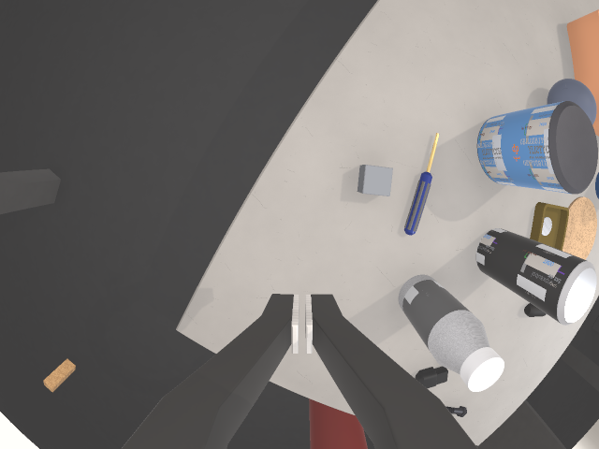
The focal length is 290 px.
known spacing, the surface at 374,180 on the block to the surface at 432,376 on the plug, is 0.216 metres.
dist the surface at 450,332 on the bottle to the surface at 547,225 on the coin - 0.199 metres
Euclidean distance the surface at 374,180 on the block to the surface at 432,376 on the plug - 0.216 metres
